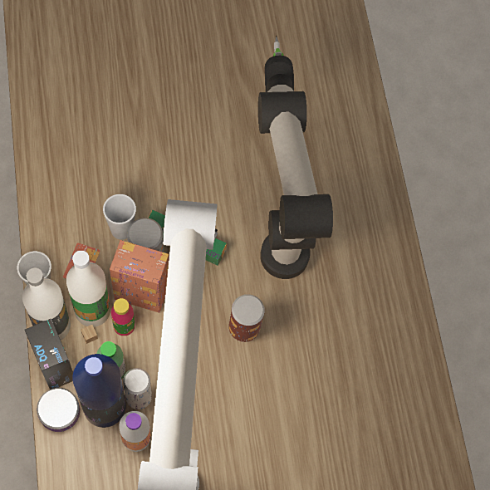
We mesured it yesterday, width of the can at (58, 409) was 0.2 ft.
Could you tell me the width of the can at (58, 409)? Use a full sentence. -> The can at (58, 409) measures 0.2 ft across.
